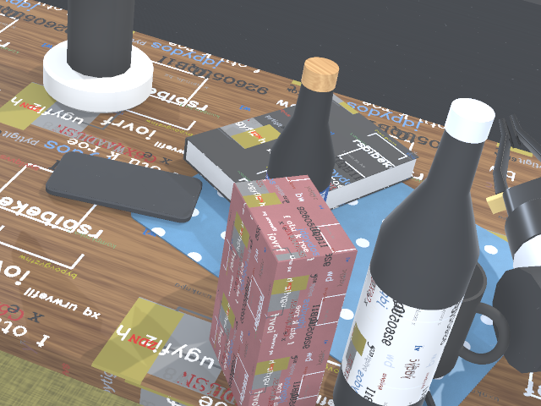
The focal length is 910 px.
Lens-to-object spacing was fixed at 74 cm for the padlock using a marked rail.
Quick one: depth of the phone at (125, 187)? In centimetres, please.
roughly 96.8 cm
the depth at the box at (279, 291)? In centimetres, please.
roughly 67 cm
